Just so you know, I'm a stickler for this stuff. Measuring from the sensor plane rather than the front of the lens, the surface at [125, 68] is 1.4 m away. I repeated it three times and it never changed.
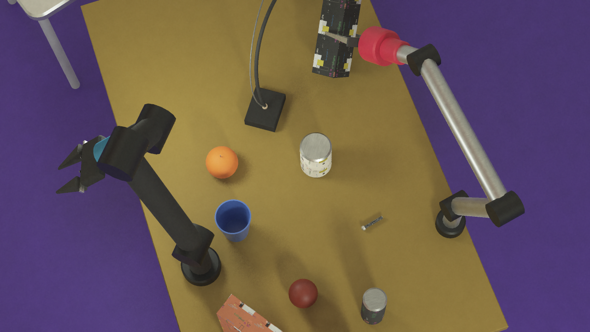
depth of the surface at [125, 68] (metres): 1.4
